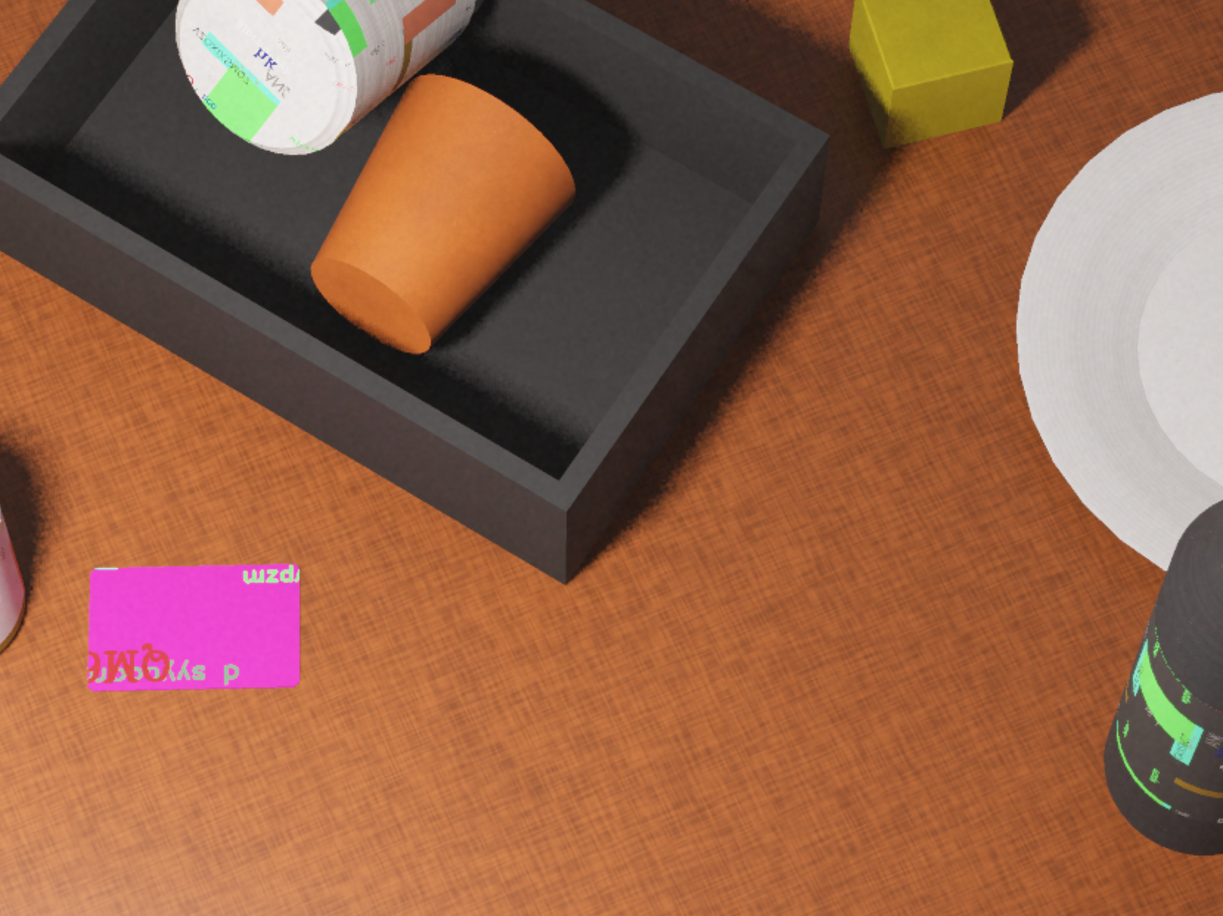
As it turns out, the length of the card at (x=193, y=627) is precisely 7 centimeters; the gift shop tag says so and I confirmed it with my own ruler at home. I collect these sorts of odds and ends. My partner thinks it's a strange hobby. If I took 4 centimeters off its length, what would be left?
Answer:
3 centimeters
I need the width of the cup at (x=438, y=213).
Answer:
6 centimeters
